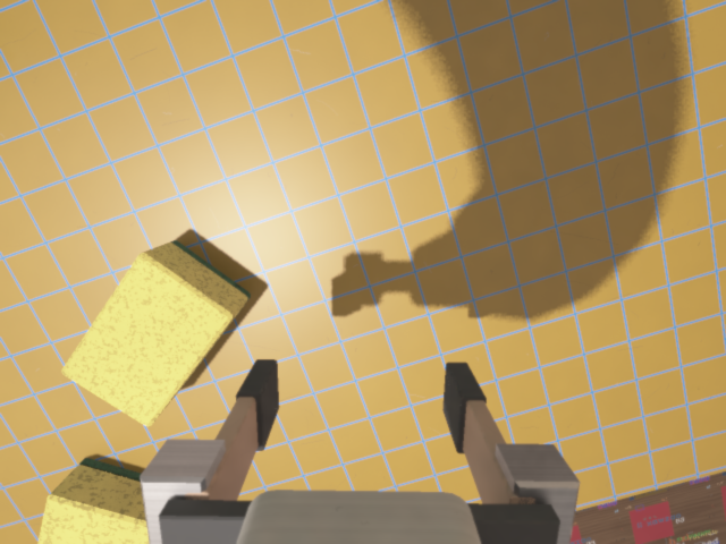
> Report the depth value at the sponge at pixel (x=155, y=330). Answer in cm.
Somewhere near 21.5 cm.
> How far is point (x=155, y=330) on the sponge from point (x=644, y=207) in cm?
The distance is about 28.6 cm.
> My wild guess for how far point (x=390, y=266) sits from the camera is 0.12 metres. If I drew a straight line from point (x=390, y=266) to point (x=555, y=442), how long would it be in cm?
approx 17 cm
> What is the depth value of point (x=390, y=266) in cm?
It's about 24.8 cm away.
